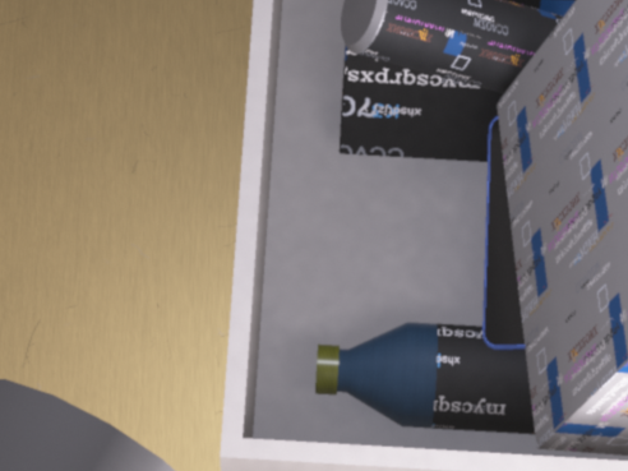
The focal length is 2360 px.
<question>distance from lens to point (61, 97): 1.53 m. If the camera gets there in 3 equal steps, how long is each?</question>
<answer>0.51 m</answer>
